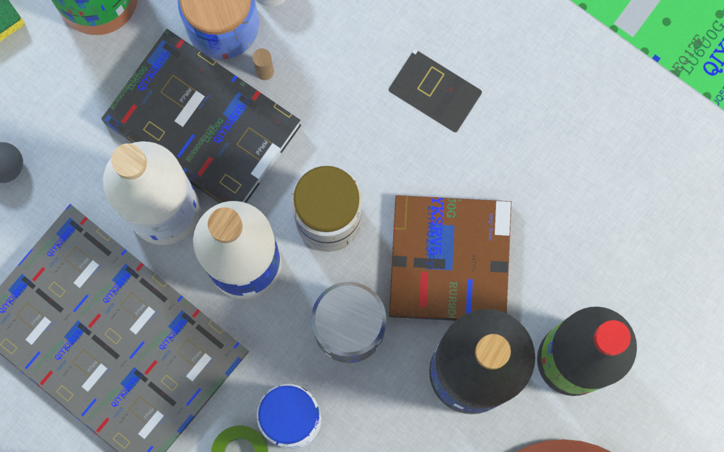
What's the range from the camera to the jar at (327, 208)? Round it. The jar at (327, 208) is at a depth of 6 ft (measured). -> 6 ft.
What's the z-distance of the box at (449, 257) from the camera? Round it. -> Approx. 6 ft.
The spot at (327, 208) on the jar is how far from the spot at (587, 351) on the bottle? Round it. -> Approx. 1 ft.
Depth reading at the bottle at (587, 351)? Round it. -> Approx. 6 ft.
